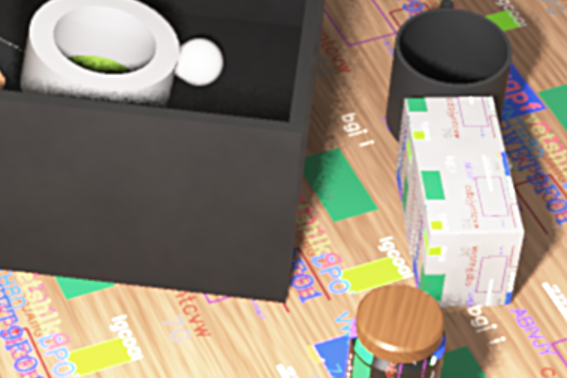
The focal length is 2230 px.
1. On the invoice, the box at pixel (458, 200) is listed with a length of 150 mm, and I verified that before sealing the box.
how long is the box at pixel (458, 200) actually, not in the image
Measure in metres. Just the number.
0.15
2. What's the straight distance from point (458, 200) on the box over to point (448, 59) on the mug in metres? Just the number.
0.2
